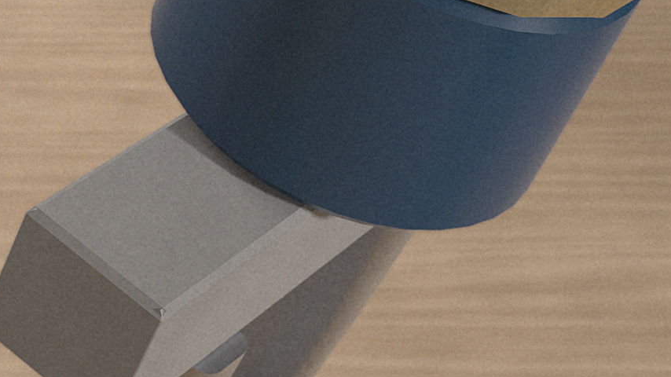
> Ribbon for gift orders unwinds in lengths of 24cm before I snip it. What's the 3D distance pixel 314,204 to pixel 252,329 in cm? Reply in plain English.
Straight line: 9.2cm.
